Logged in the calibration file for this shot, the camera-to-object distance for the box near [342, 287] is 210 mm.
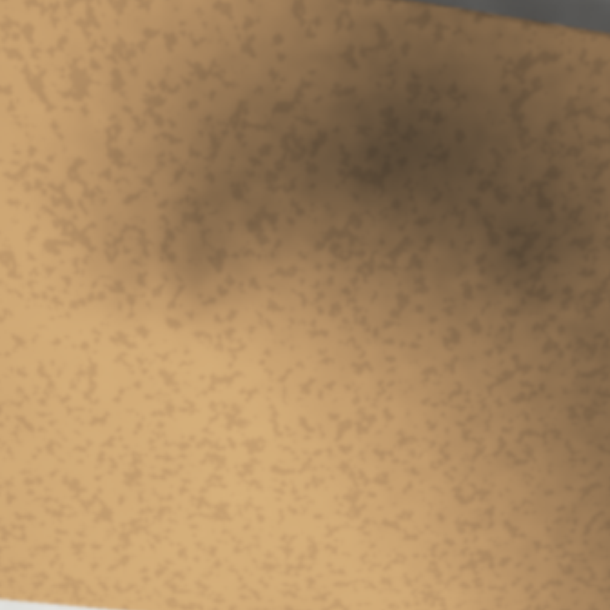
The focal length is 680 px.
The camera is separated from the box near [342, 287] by 210 mm.
